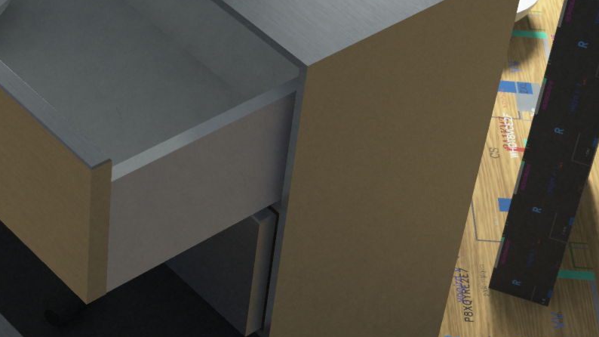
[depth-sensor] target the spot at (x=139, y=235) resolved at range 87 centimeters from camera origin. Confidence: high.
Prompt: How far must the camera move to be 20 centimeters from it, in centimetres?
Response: 67

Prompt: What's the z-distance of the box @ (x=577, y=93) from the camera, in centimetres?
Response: 135

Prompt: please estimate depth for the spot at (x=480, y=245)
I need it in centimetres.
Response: 155.4

